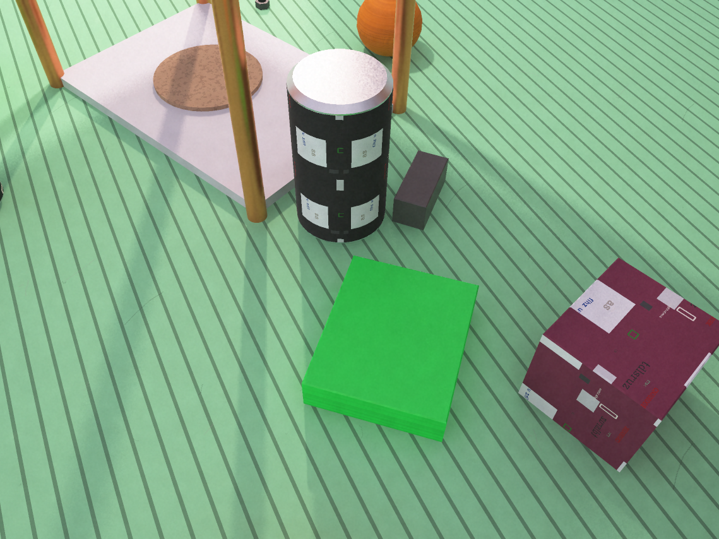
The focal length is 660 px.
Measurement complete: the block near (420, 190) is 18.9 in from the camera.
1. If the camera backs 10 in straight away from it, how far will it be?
28.9 in
